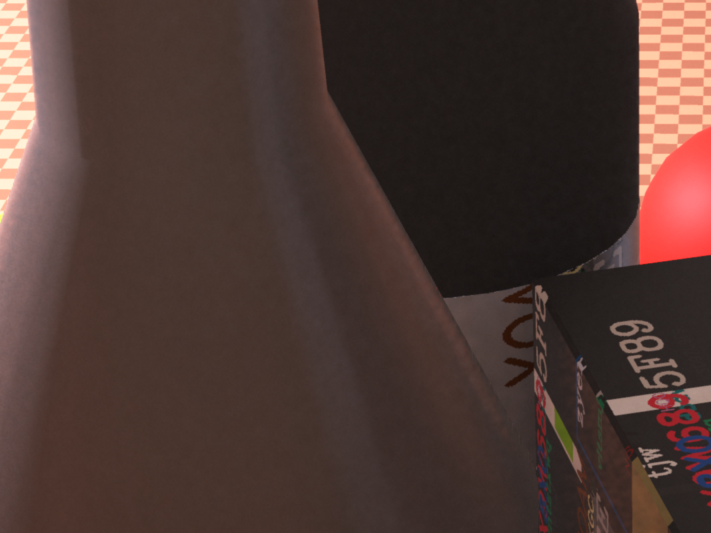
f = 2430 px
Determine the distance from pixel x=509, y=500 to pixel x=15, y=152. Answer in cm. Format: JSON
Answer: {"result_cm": 58}
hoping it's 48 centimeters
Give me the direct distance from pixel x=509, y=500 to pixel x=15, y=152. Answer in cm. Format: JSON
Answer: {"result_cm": 58}
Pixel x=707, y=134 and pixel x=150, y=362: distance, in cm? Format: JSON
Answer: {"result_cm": 44}
